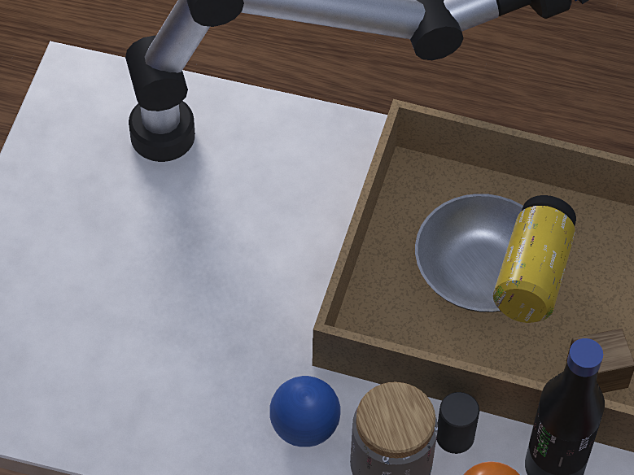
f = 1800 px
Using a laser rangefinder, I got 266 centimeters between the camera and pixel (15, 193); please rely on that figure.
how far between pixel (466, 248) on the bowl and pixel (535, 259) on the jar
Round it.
19 centimeters

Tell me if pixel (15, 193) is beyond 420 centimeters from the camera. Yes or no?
no

